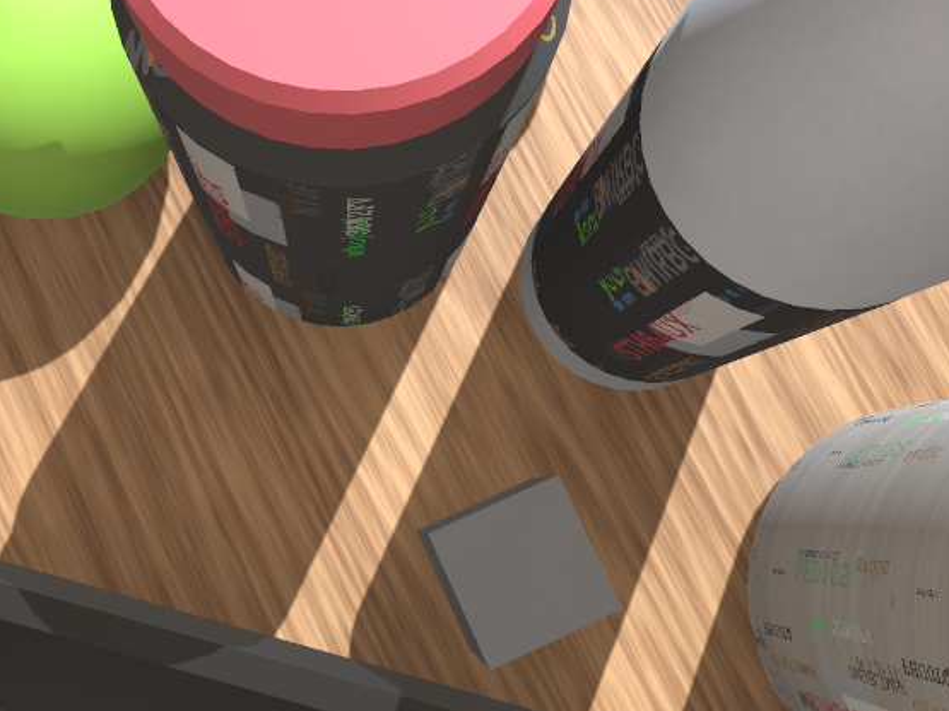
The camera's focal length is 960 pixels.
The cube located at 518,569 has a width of 3.2 centimeters.
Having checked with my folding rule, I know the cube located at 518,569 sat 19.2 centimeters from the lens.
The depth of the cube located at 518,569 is 19.2 centimeters.
